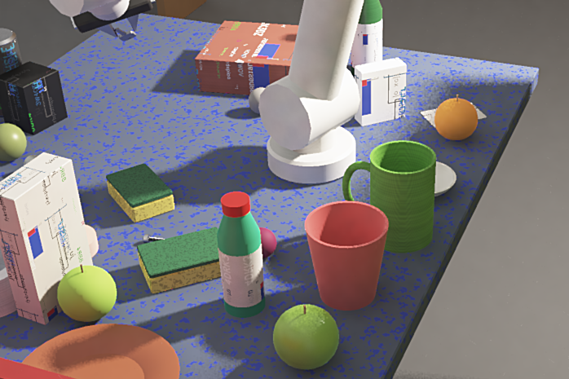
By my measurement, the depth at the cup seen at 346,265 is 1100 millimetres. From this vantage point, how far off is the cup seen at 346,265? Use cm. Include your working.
Depth ≈ 110.0 cm (from the question)
So the depth is 110.0 cm.
